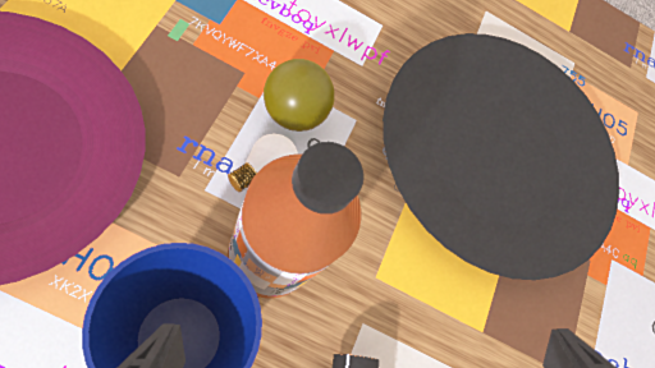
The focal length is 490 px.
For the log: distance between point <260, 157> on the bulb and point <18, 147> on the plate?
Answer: About 169 mm.
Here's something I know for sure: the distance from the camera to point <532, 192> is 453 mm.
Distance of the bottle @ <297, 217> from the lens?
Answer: About 230 mm.
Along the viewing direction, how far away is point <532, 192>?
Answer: 453 mm.
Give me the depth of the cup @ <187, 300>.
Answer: About 342 mm.
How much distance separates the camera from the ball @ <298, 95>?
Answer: About 367 mm.
